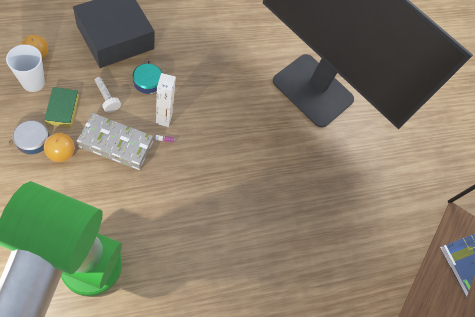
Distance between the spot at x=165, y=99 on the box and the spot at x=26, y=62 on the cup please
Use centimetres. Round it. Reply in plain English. About 41 centimeters.
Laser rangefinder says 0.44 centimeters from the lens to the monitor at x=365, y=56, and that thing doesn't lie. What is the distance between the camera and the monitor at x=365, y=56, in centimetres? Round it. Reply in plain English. 0.44 centimeters can't be right. It looks like about 122 centimeters.
